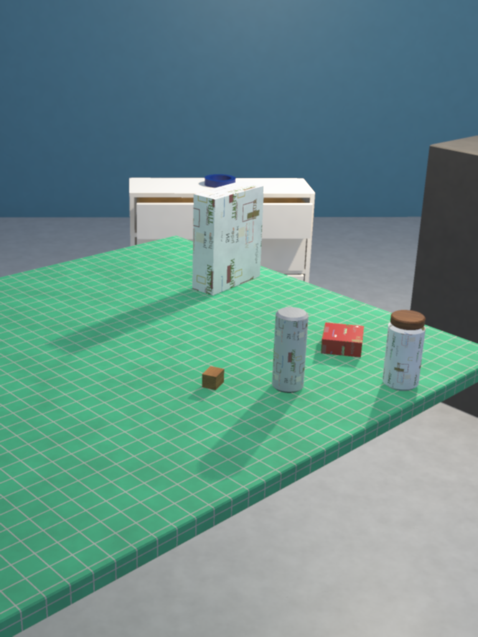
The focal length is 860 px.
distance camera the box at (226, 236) About 1.79 m.
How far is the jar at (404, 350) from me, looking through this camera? About 1.39 m.
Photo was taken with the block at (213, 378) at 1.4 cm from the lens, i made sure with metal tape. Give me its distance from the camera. That 1.4 cm doesn't fit this picture. I'd estimate 1.4 m.
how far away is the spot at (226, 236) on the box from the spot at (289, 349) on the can About 0.48 m.
